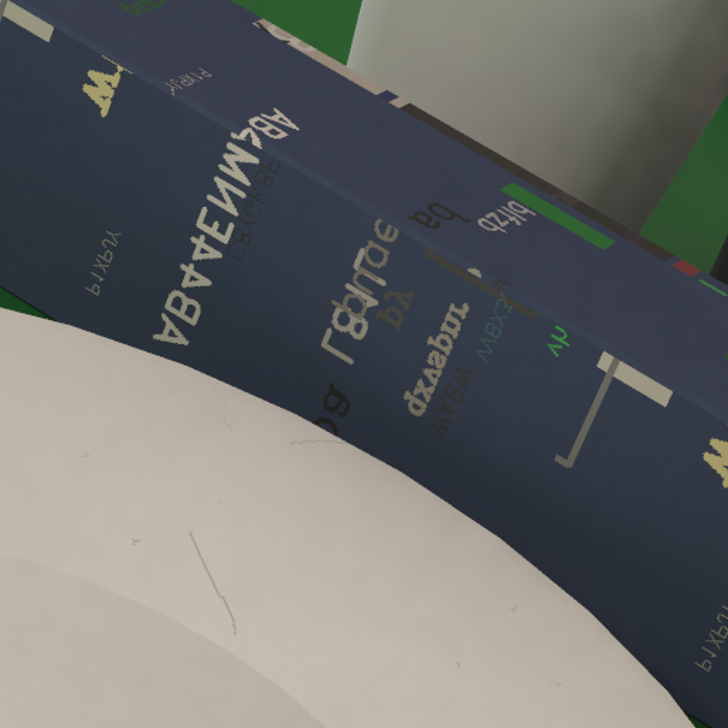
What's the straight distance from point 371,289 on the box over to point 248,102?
Approximately 3 centimetres
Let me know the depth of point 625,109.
Approximately 55 centimetres
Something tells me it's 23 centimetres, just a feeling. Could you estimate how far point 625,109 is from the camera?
Approximately 55 centimetres
